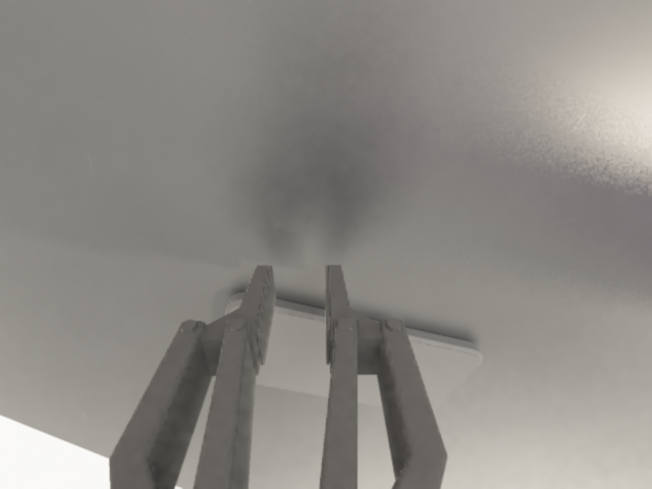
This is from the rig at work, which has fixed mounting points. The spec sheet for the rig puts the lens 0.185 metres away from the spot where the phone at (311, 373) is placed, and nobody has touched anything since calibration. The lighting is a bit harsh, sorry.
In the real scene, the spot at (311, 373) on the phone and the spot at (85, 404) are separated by 0.172 metres, point to point.
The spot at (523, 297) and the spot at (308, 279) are 0.107 metres apart.
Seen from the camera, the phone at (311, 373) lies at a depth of 0.185 metres.
